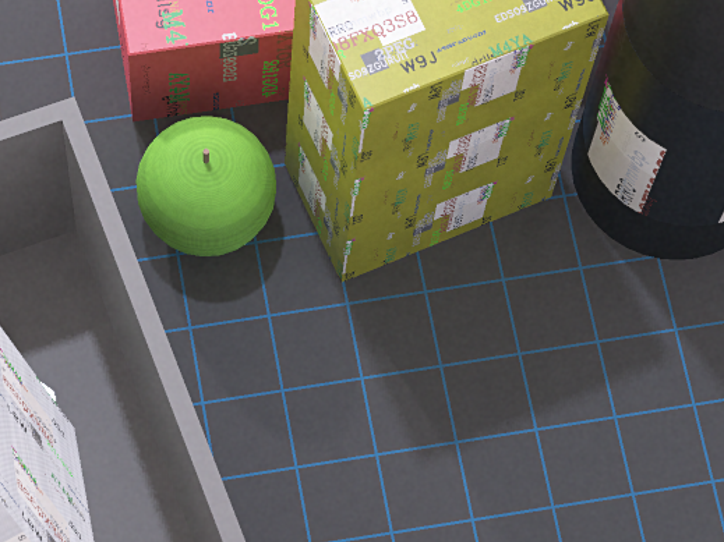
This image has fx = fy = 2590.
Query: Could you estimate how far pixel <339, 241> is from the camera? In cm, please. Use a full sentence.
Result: Pixel <339, 241> is at a depth of 109.2cm.
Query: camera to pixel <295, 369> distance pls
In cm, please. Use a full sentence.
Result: The camera sees pixel <295, 369> at a depth of 110.8cm.
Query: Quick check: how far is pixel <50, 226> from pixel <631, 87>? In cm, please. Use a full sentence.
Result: As the crow flies, pixel <50, 226> to pixel <631, 87> is 26cm.
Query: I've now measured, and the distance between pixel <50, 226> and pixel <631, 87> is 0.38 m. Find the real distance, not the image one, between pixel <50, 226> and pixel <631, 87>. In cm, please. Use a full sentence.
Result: The vector from pixel <50, 226> to pixel <631, 87> has a length of 38cm.
